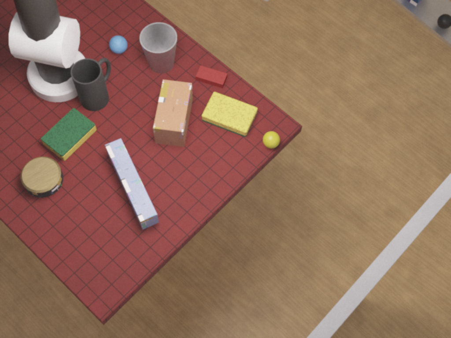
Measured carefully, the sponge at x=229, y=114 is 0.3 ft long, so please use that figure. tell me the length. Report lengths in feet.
0.3
